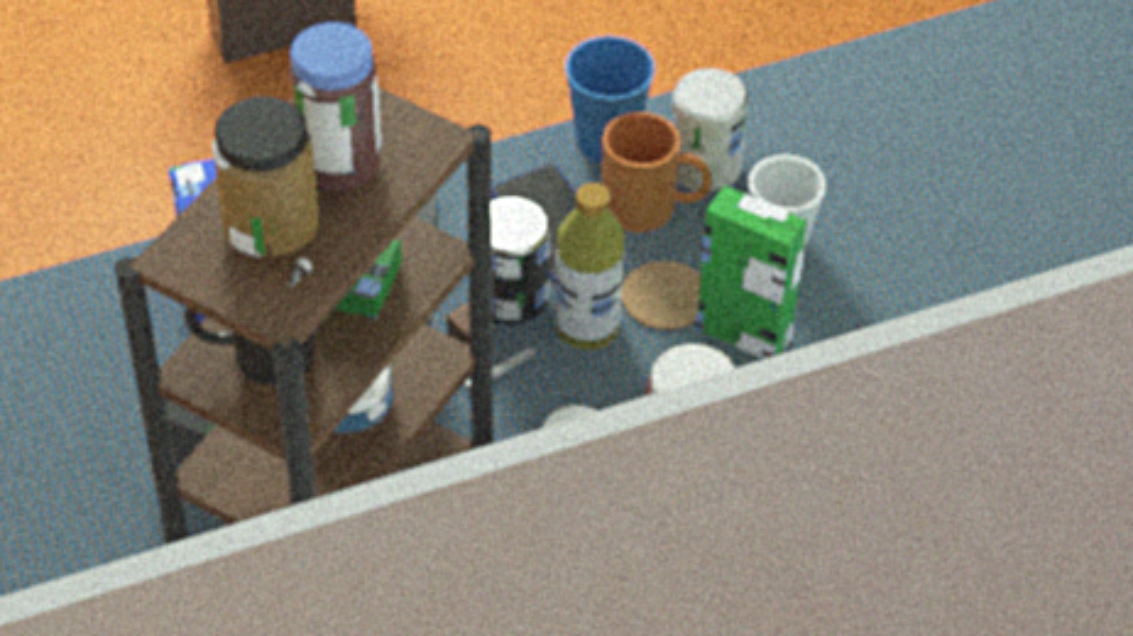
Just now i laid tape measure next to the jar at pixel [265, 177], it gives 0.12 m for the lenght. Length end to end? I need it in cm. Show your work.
Physical size ≈ 12.0 cm, as given
There's nothing to calculate: the length is 12.0 cm.
